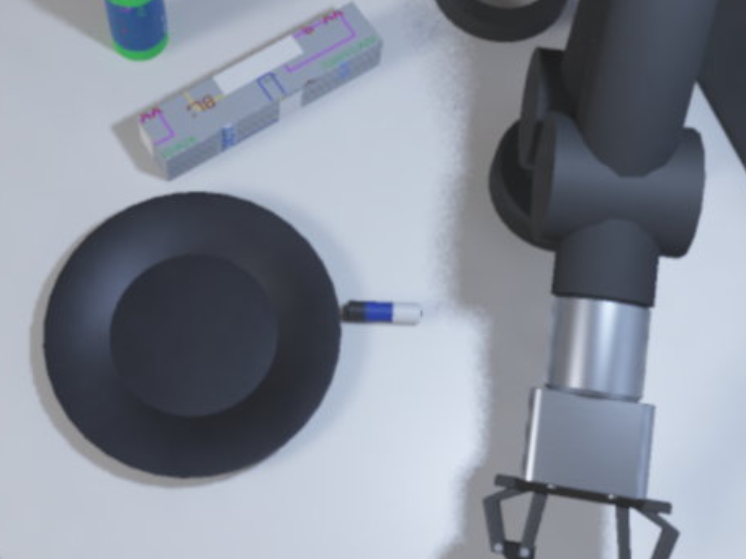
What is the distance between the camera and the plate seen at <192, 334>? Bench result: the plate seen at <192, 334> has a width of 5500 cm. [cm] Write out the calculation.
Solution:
5500 cm can't be right, so I'll go by the picture.
Real span ≈ 20.2 cm
Edge pixels: (43, 335), (341, 335)
Span in pixels = 341 − 43 = 298 px
Focal length ≈ 1320 px
Distance from the camera = focal length × real span ÷ span in pixels = 1320 × 20.2 ÷ 298 = 89.5 cm
